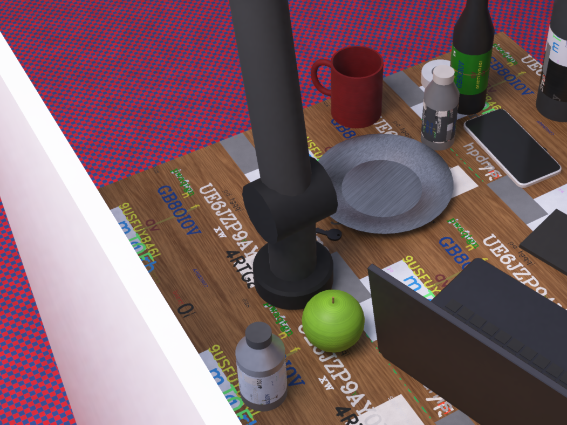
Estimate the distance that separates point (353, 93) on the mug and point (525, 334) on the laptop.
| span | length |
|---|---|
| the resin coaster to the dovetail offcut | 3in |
Point (353, 93) on the mug and point (525, 334) on the laptop are 17.9in apart.
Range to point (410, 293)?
Seen from the camera, point (410, 293) lies at a depth of 43.7in.
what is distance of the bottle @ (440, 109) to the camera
The range from the camera to the bottle @ (440, 109) is 58.5in.
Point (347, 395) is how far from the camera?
The range from the camera to point (347, 395) is 49.3in.
